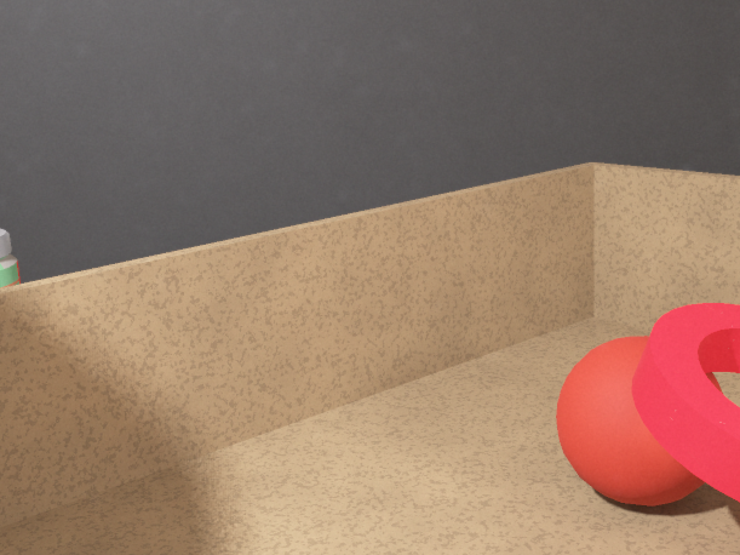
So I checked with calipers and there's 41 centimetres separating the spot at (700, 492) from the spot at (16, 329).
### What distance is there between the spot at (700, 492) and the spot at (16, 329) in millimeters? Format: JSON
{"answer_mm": 410}

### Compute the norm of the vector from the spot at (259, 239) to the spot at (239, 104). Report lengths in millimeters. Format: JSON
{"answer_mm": 453}

